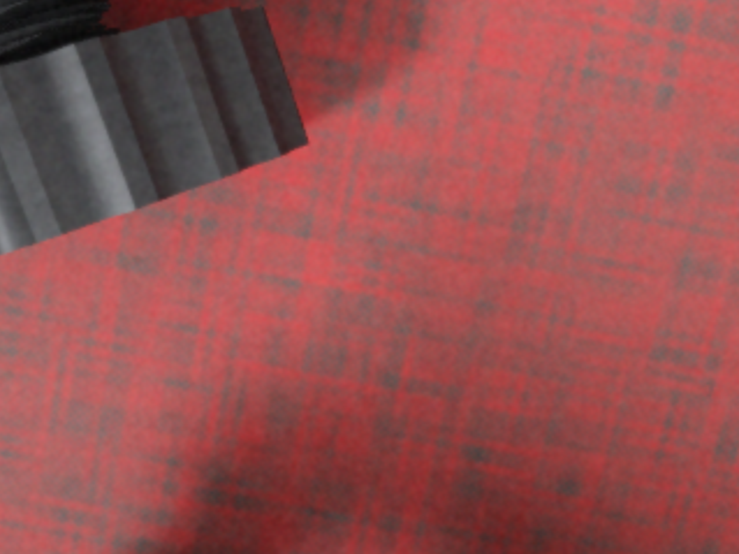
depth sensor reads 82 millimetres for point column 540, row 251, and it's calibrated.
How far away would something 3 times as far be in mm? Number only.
246
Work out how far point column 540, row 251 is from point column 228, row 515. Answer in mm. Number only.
31
